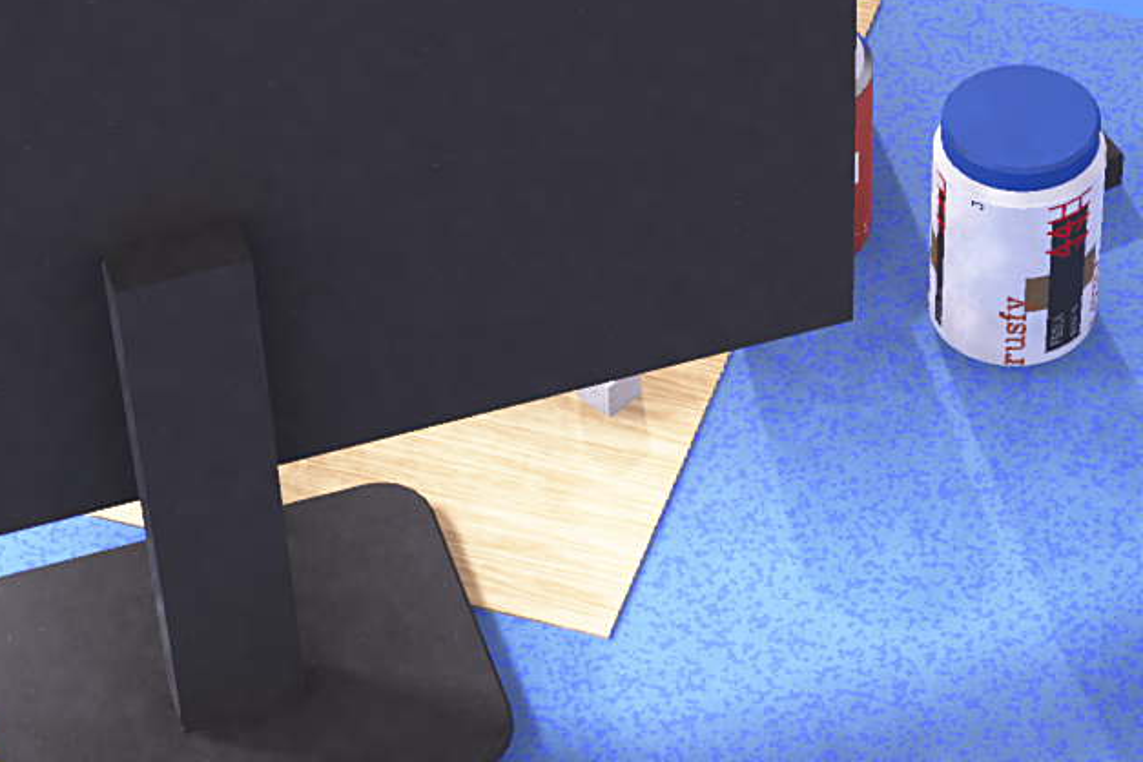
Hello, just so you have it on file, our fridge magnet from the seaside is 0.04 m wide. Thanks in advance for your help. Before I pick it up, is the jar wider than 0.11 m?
No.
